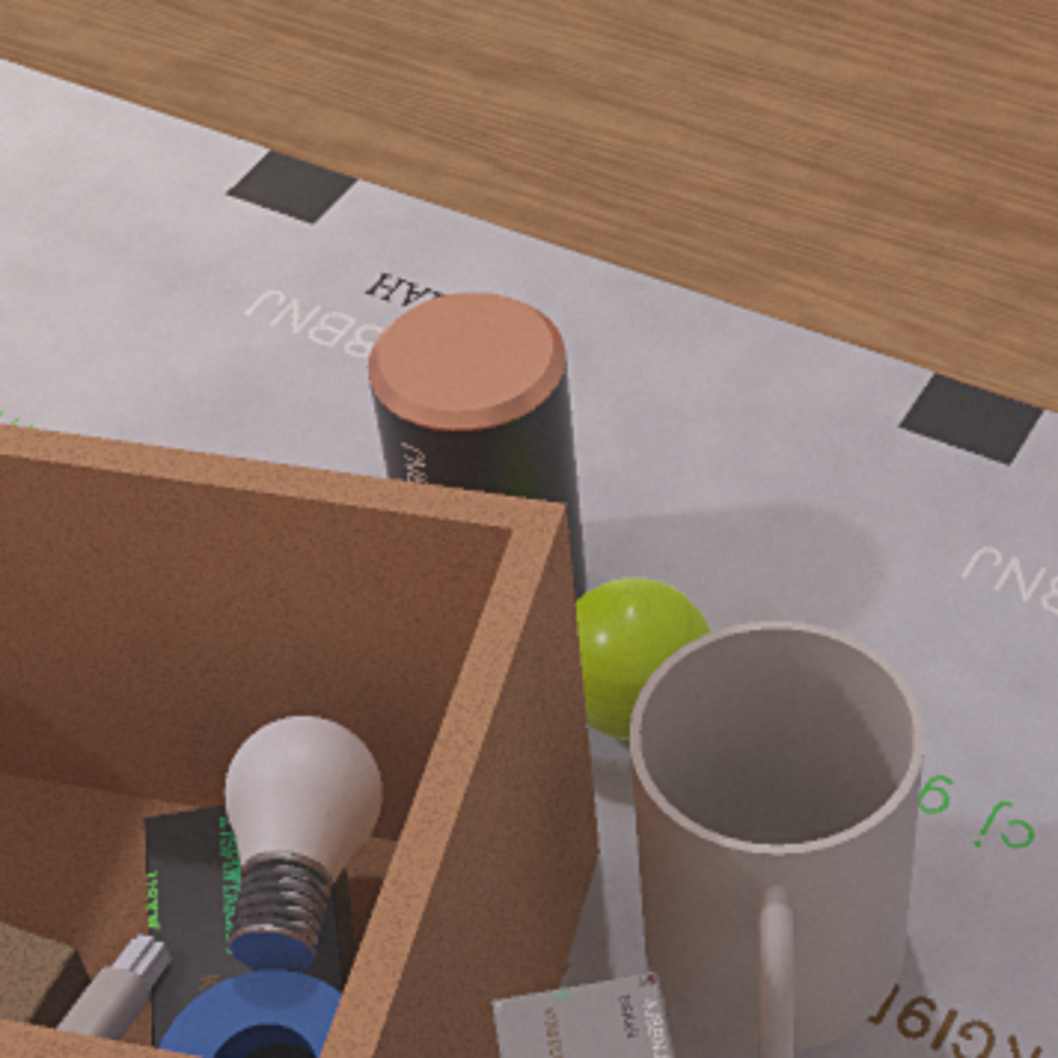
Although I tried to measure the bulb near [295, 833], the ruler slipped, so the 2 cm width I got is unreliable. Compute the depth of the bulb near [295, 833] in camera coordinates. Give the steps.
Physical span ≈ 3.5 cm
Opposite edges: (239, 844), (361, 844)
Span in pixels = 361 − 239 = 122 px
Focal length ≈ 2200 px
Depth = focal length × physical span ÷ span in pixels = 2200 × 3.5 ÷ 122 = 63.1 cm
